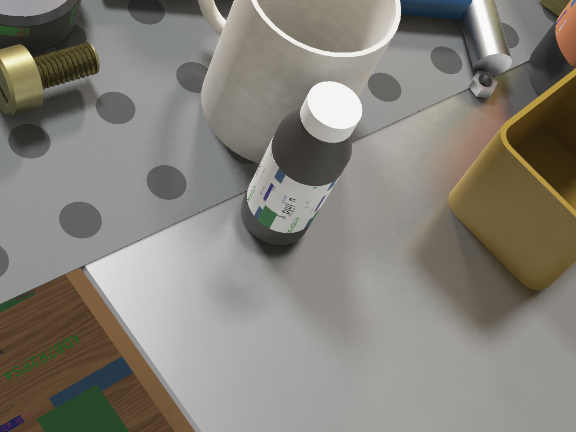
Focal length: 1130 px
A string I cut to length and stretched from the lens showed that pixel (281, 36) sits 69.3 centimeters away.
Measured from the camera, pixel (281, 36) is 69.3 centimeters away.
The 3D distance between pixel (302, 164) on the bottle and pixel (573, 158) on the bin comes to 29.1 centimeters.
